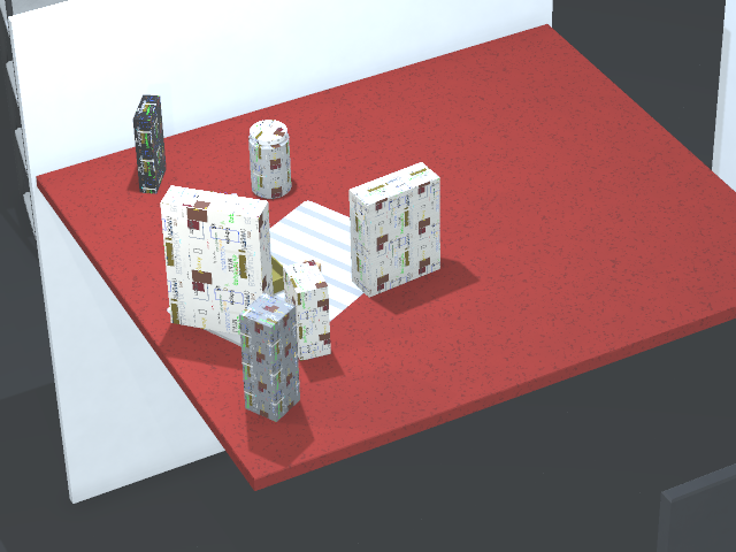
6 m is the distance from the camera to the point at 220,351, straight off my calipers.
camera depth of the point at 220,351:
6 m
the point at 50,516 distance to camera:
7.32 m
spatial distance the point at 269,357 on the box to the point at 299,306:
0.24 m
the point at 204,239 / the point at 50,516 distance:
1.74 m
